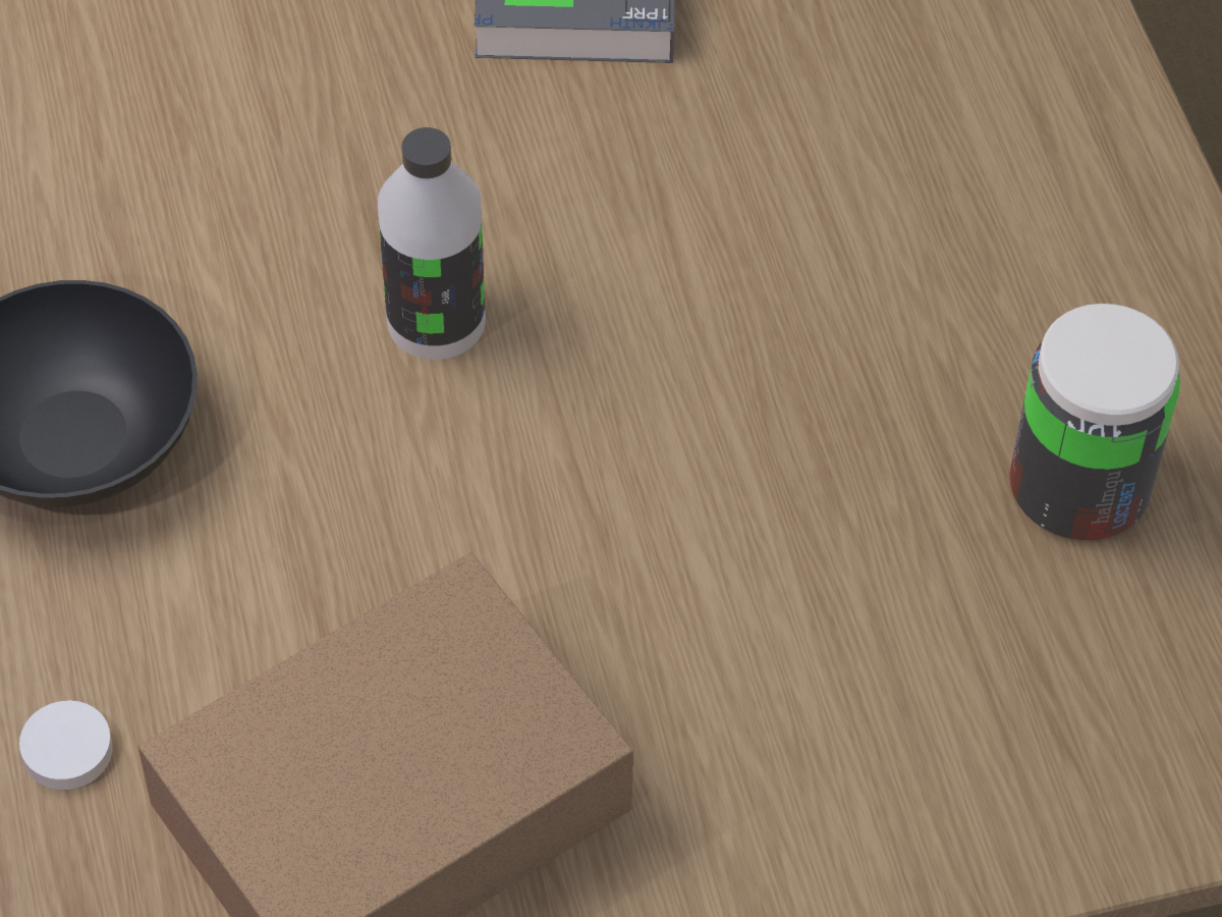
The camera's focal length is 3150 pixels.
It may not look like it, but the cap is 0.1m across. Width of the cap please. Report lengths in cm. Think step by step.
Actual span ~ 10.0 cm (given)
There's nothing to calculate: the width is 10.0 cm.
